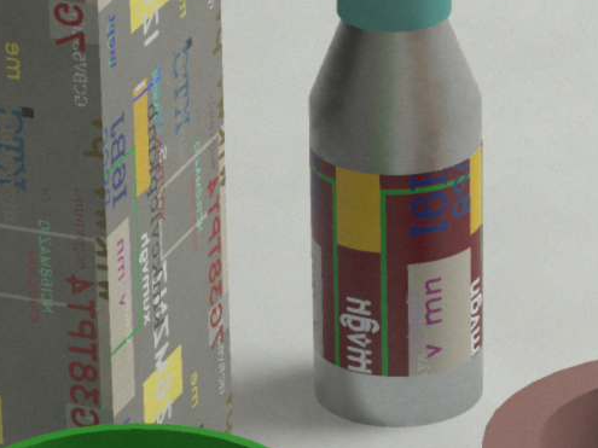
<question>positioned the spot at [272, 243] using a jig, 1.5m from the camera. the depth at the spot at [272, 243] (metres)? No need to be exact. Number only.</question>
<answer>1.5</answer>
